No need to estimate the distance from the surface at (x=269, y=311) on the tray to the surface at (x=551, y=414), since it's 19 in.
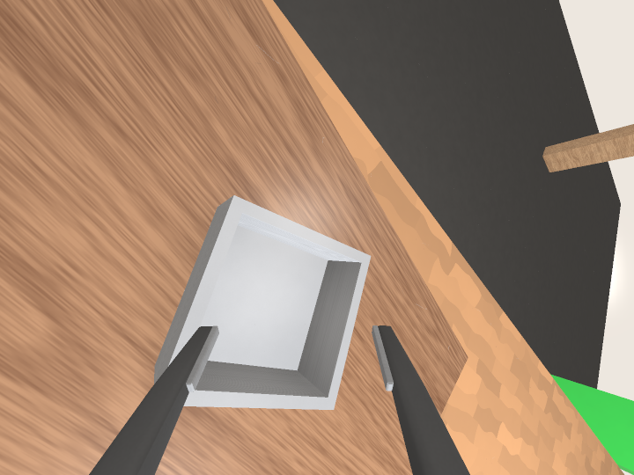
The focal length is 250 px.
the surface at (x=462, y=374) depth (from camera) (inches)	10
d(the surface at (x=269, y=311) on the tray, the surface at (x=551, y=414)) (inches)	19
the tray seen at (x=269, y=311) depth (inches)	5.8
